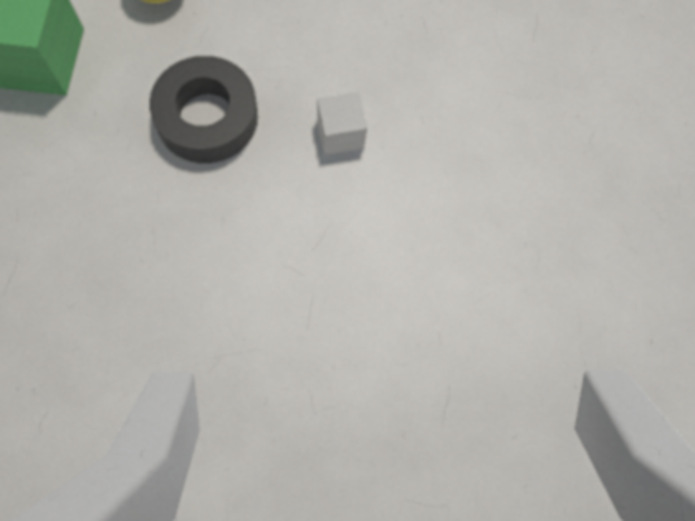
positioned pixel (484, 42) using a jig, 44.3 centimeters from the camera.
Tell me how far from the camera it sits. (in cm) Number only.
44.3
